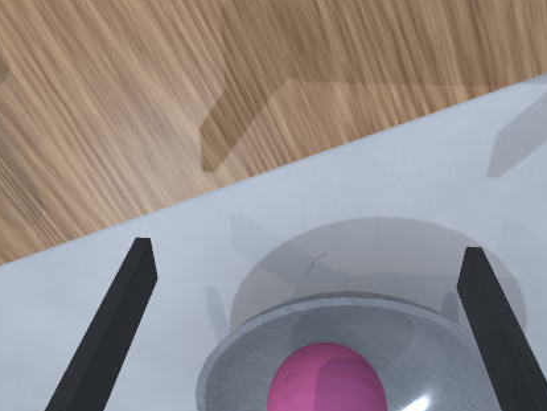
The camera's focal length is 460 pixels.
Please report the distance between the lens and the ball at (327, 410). 143 millimetres
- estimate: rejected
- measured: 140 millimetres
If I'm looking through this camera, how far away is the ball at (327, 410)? 140 millimetres
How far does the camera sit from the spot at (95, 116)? 133 millimetres
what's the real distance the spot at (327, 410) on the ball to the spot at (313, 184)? 66 millimetres
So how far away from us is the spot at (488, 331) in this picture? 99 millimetres
